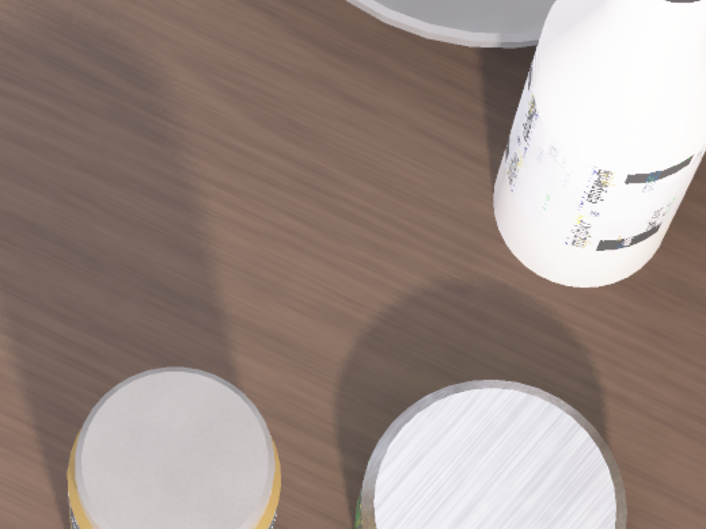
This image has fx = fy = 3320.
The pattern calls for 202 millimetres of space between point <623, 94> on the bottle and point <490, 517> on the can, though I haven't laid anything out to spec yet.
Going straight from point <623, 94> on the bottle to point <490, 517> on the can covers 159 millimetres.
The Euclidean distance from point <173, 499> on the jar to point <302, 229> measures 163 millimetres.
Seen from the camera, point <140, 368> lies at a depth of 1095 millimetres.
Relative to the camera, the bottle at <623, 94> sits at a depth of 964 millimetres.
